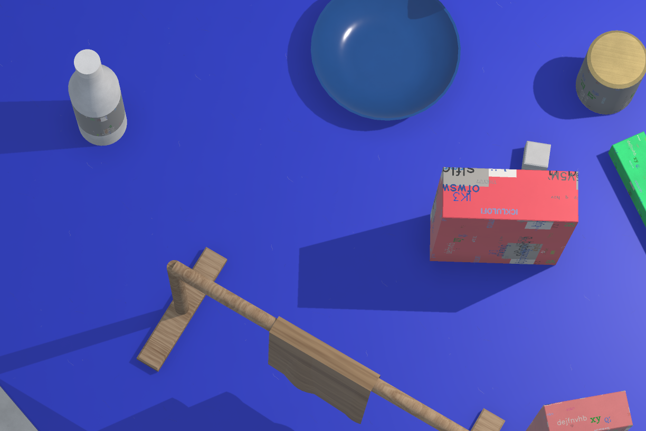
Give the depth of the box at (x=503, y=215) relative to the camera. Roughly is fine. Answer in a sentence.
Along the camera's viewing axis, the box at (x=503, y=215) is 2.5 m out.
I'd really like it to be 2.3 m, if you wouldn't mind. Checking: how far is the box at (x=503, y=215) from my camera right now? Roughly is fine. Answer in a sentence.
The camera is separated from the box at (x=503, y=215) by 2.5 m.
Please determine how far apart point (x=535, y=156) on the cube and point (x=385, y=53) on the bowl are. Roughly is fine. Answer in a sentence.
Taking depth into account, point (x=535, y=156) on the cube and point (x=385, y=53) on the bowl are 0.2 m apart.
